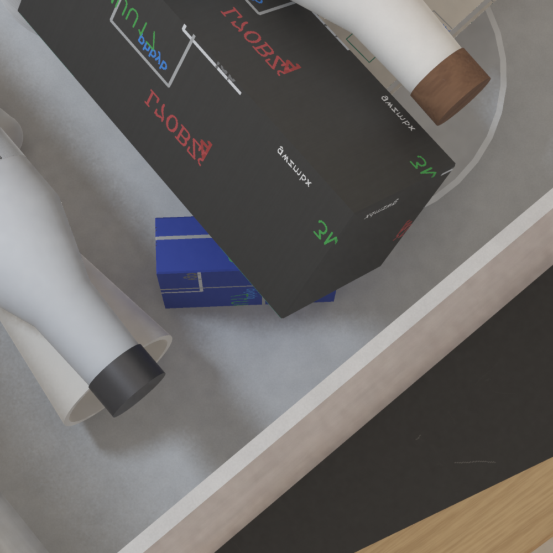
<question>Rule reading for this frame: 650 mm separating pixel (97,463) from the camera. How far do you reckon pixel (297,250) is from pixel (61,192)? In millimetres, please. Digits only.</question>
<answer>171</answer>
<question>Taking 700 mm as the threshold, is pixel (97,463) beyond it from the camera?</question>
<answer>No.</answer>
